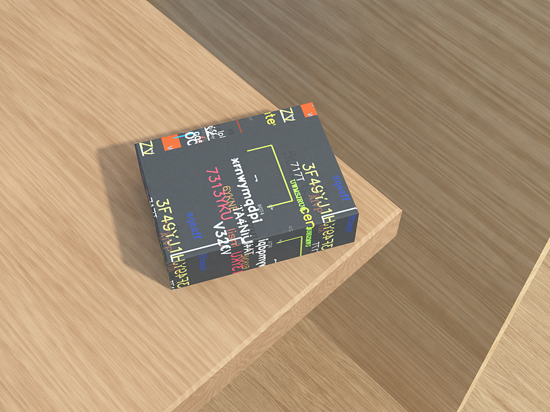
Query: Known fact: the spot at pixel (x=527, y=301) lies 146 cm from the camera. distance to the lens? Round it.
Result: 146 cm
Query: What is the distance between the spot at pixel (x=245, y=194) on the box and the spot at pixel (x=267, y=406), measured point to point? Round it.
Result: 99 cm
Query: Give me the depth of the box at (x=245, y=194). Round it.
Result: 43 cm
